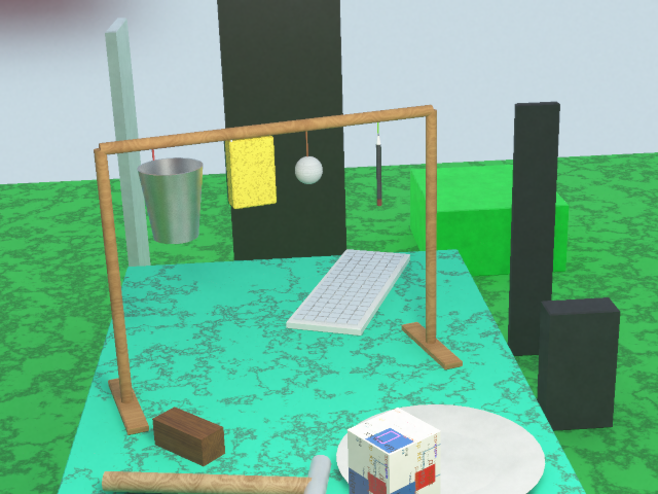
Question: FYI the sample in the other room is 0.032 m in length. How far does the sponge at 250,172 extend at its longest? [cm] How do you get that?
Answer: Distance from the camera ≈ 148.2 cm
Edges: (248, 138), (252, 206)
Apparent size = √((252 − 248)² + (206 − 138)²) = 68 px
Focal length ≈ 1060 px
Actual size = distance from the camera × apparent size ÷ focal length = 148.2 × 68 ÷ 1060 = 9.5 cm
